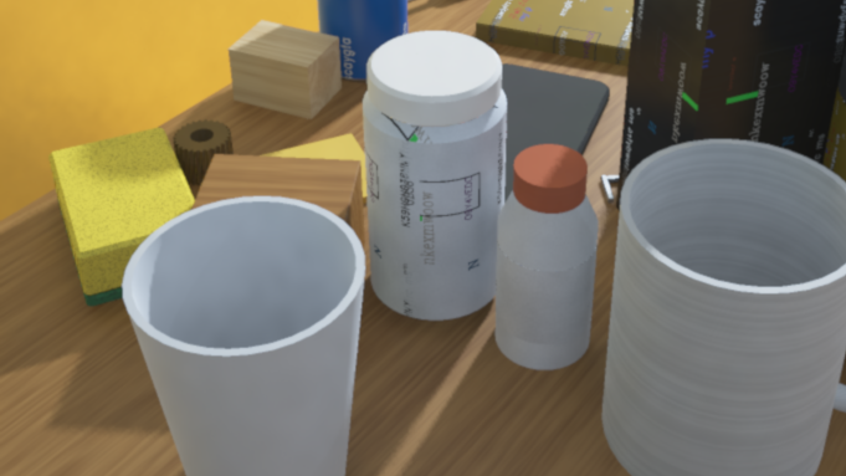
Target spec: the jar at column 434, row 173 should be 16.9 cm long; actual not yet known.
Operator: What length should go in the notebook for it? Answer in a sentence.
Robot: The span of the jar at column 434, row 173 along its longest direction is 12.8 cm.
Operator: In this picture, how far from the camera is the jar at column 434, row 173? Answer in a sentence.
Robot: The jar at column 434, row 173 sits 49.6 cm from the camera.
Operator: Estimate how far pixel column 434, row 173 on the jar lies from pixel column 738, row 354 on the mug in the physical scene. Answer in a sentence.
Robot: The segment joining pixel column 738, row 354 on the mug and pixel column 434, row 173 on the jar has a length of 14.5 cm.
